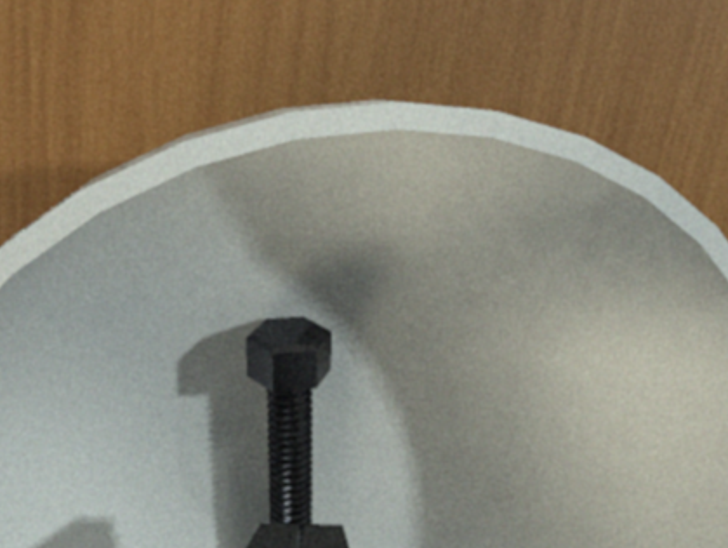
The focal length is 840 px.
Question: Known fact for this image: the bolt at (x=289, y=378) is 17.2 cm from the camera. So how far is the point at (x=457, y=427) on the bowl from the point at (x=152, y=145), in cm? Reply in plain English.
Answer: I get 9.8 cm.

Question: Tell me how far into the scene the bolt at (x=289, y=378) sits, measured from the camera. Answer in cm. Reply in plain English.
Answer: 17.2 cm from the camera.

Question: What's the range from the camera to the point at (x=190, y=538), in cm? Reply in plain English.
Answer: It's 20 cm away.

